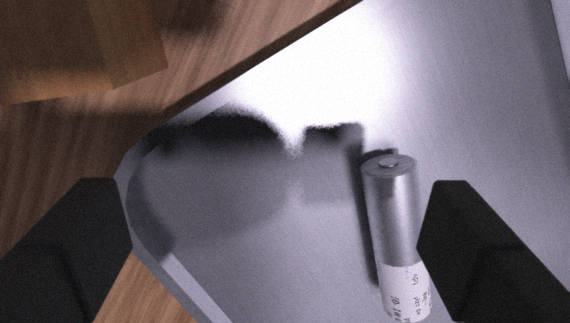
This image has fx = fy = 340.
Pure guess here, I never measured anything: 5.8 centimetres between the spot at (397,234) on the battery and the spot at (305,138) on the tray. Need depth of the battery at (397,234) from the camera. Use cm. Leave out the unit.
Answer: 12.7
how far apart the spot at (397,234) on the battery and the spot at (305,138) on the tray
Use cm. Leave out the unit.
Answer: 5
